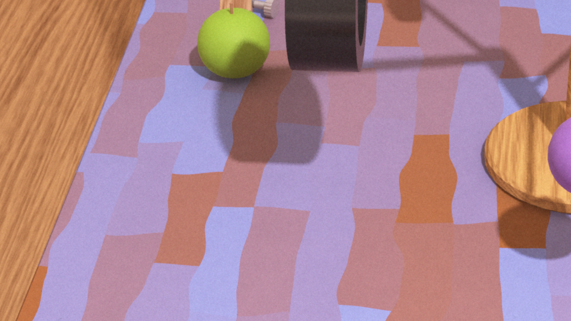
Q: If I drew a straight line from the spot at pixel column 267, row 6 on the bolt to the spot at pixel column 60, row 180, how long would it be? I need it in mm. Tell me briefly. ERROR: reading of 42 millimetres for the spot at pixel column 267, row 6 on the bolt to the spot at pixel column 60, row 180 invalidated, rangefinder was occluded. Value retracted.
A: Around 1077 millimetres, point to point.
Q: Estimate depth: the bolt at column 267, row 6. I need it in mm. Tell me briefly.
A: Its depth is about 1408 millimetres.
